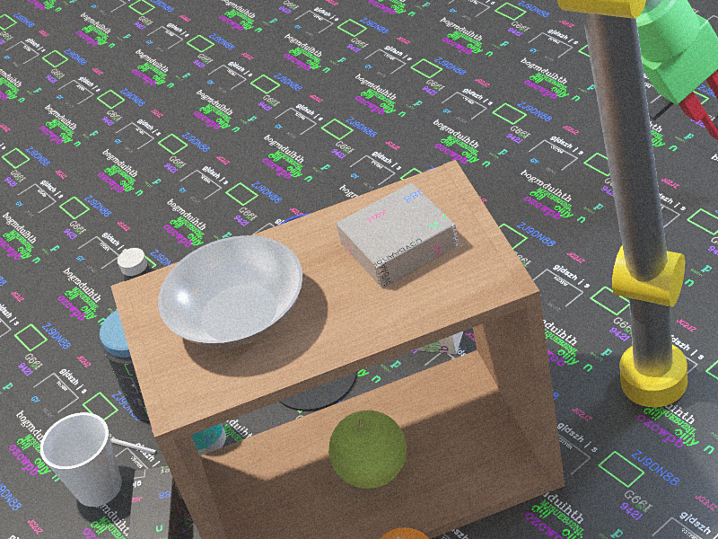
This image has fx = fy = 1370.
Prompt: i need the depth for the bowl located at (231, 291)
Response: Seen from the camera, the bowl located at (231, 291) lies at a depth of 48.7 inches.

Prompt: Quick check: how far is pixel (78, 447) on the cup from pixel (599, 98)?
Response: In the real scene, pixel (78, 447) on the cup and pixel (599, 98) are separated by 27.4 inches, point to point.

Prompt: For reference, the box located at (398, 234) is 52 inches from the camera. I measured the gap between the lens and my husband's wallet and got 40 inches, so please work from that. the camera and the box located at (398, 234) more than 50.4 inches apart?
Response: Yes.

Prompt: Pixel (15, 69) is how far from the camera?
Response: In camera coordinates, pixel (15, 69) has a depth of 89.4 inches.

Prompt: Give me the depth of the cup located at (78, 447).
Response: The depth of the cup located at (78, 447) is 62.8 inches.

